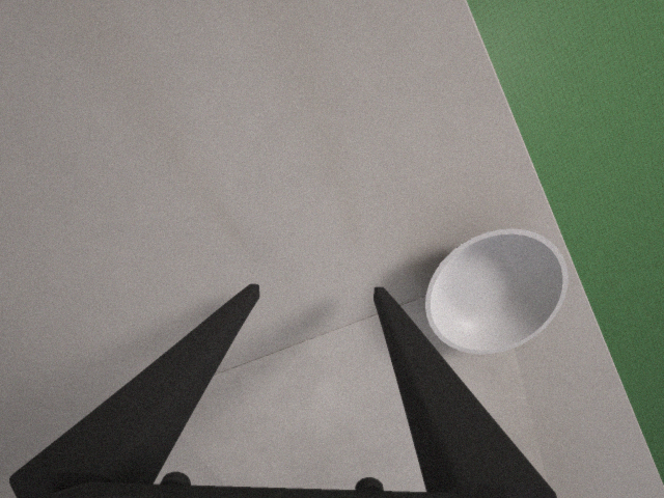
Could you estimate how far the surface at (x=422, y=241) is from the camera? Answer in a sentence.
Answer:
The range from the camera to the surface at (x=422, y=241) is 6.5 inches.
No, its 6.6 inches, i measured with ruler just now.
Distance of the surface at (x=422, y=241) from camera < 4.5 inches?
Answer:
no
